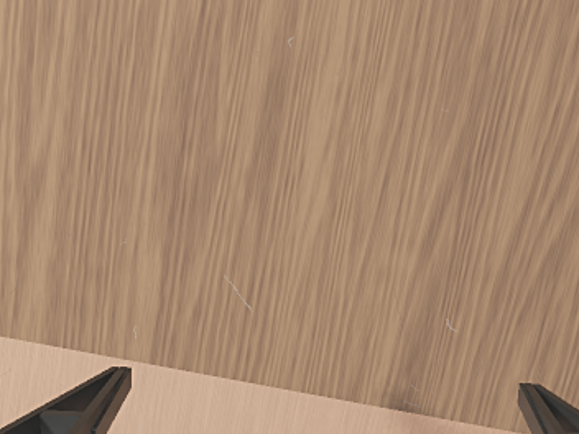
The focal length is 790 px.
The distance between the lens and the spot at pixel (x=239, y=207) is 9.8 inches.
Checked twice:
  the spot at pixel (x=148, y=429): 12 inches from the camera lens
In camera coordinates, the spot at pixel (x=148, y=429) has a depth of 12 inches.
